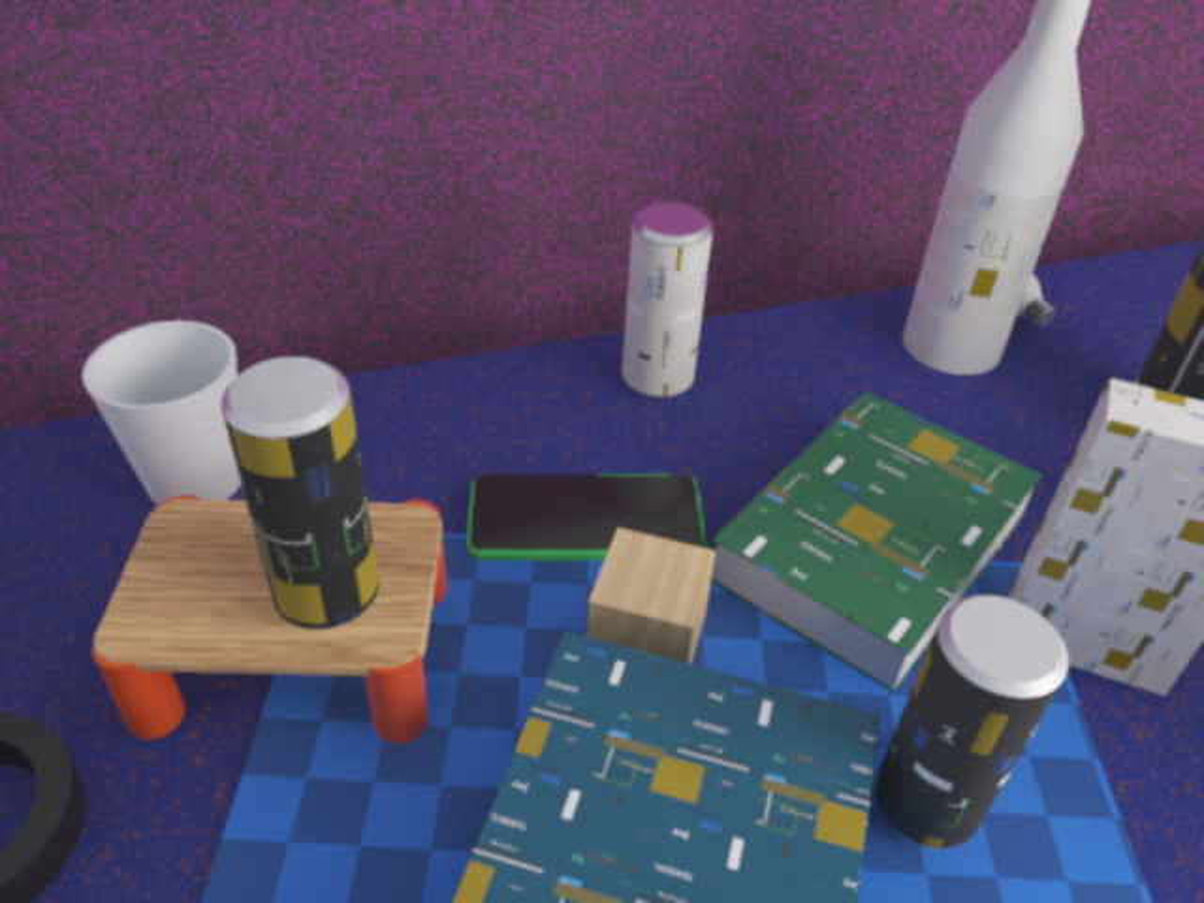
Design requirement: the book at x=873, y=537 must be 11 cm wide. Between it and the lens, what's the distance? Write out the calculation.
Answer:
True size ≈ 12.9 cm
Edges: (783, 471), (971, 586)
Apparent size = √((971 − 783)² + (586 − 471)²) = 220 px
Focal length ≈ 1040 px
Depth = focal length × true size ÷ apparent size = 1040 × 12.9 ÷ 220 = 61.0 cm
